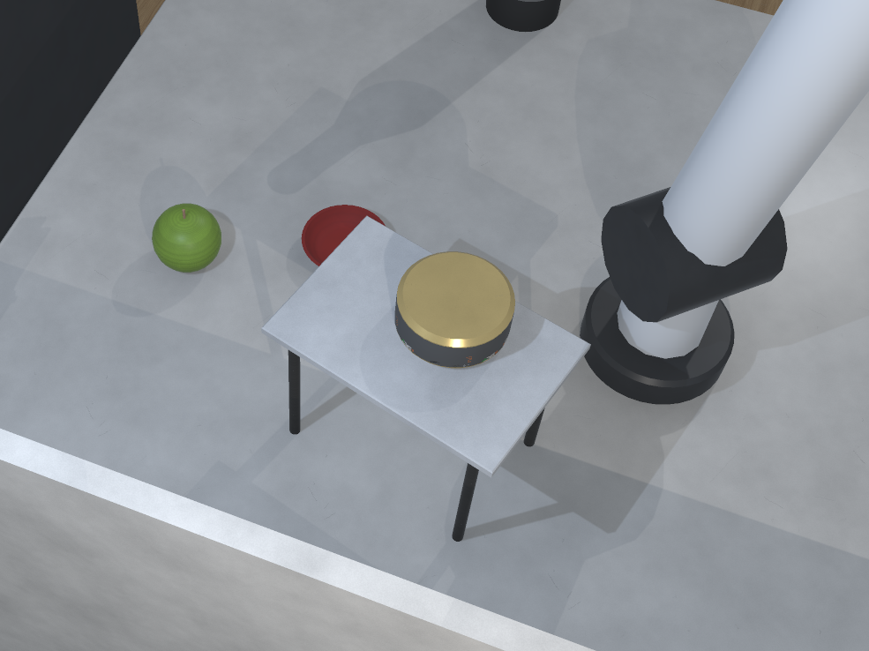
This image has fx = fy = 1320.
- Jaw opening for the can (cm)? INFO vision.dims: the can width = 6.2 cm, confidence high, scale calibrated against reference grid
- From what you told me, 6.2 cm.
